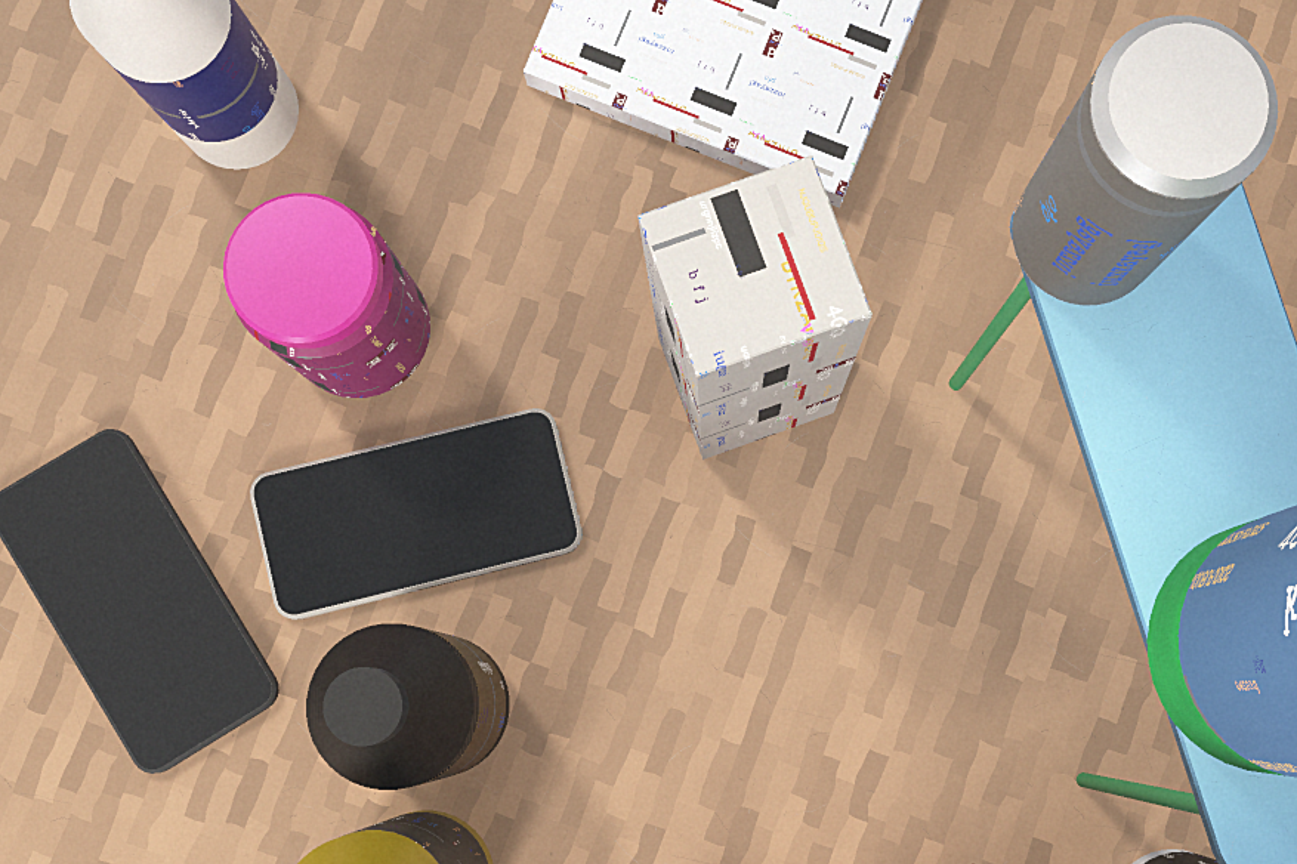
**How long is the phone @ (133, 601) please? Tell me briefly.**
Along its longest axis, the phone @ (133, 601) measures 15.6cm.

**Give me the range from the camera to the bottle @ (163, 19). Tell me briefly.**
The bottle @ (163, 19) has a depth from the camera of 67cm.

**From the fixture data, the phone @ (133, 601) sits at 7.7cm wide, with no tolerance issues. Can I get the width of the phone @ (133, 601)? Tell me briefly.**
The span of the phone @ (133, 601) from edge to edge is 7.7cm.

